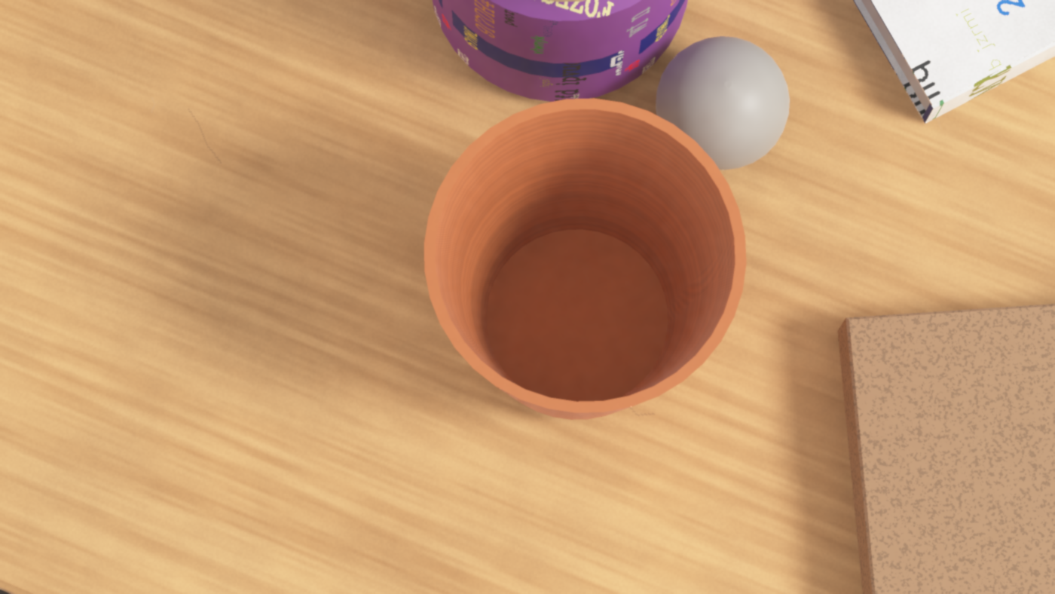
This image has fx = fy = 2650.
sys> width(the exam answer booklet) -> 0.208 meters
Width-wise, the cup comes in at 0.086 meters.
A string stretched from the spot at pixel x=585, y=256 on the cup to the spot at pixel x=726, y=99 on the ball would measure 0.066 meters.
